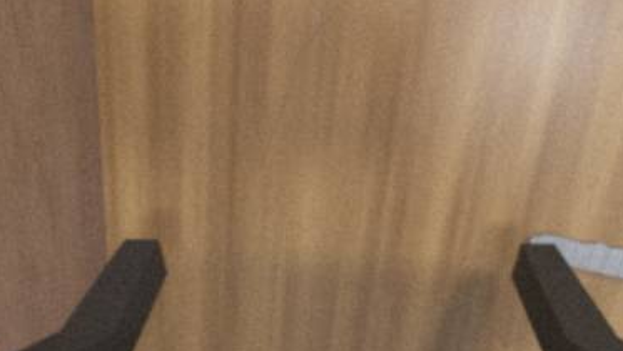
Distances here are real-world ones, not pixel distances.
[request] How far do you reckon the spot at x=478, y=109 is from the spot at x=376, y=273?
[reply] 5 cm.
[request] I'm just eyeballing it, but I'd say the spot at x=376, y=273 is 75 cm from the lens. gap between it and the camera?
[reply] 12.8 cm.
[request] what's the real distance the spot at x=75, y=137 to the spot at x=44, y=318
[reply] 14.2 cm.
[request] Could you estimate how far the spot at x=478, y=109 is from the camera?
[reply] 11.2 cm.
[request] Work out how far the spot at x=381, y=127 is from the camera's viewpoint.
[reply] 11.8 cm.
